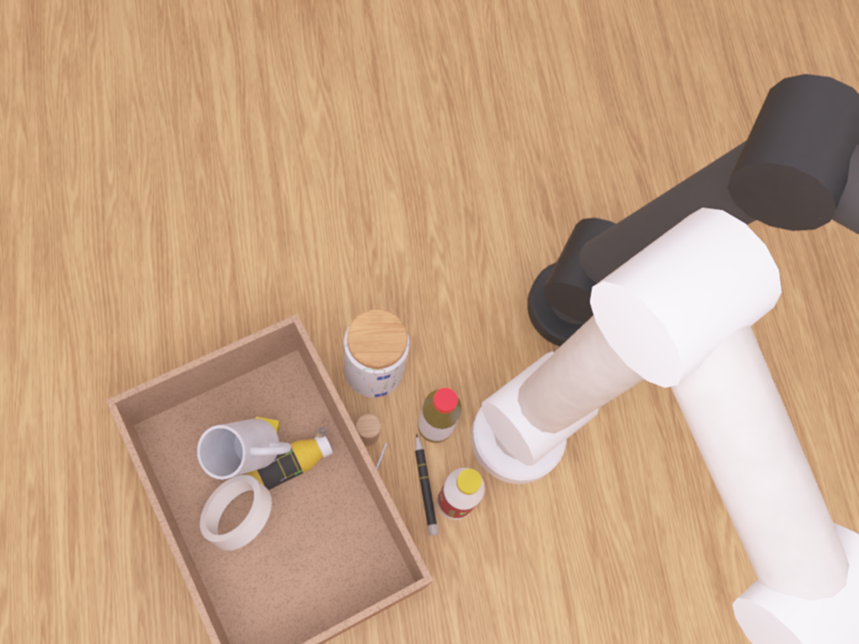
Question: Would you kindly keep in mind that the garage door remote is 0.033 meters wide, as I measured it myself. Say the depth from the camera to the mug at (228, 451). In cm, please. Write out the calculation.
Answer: Real span ~ 6.3 cm
Opposite edges: (235, 422), (250, 471)
Span in the image = sqrt((250 - 235)**2 + (471 - 422)**2) = 51 px
Focal length ~ 960 px
Distance = focal length * real span / span in the image = 960 * 6.3 / 51 = 118.6 cm
